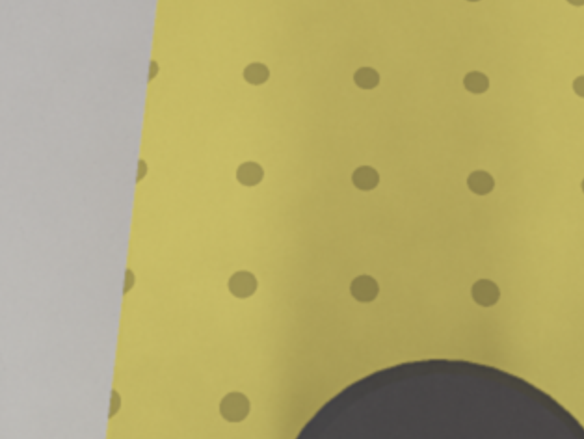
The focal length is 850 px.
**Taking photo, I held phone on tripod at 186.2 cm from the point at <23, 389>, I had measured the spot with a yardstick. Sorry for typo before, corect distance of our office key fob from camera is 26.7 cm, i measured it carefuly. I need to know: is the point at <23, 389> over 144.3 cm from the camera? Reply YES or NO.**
YES

